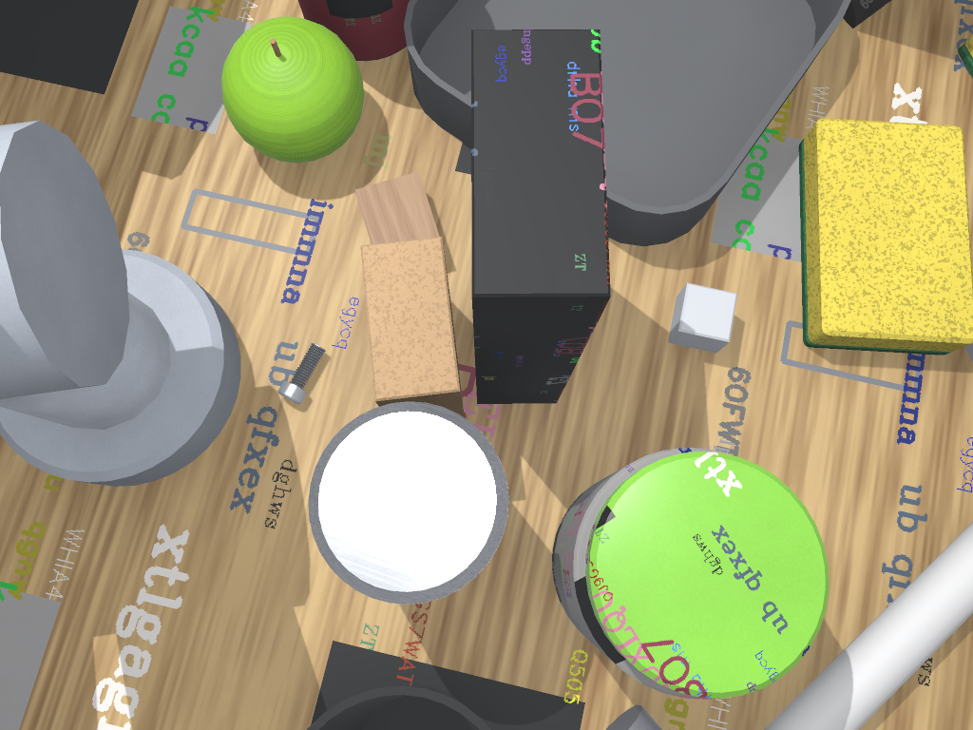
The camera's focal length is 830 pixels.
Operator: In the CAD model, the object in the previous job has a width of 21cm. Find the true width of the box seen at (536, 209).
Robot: 3.8cm.
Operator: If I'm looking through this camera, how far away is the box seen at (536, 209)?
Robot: 23.3cm.
